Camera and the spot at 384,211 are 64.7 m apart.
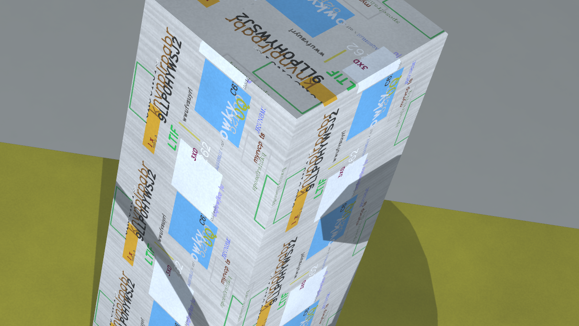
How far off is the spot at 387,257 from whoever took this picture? 62.6 cm
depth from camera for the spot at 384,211 I think there's been a mix-up: it looks like 64.7 cm, not 64.7 m.
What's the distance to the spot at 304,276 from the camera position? 47.3 cm
